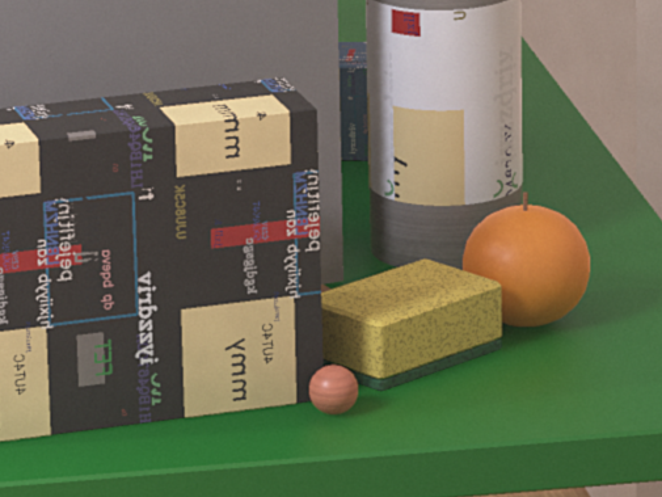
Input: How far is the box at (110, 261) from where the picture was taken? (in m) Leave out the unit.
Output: 2.46
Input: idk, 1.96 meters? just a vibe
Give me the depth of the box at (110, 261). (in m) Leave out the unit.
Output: 2.46
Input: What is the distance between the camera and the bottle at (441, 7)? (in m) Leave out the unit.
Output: 2.67
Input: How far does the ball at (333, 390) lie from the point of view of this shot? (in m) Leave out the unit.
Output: 2.49
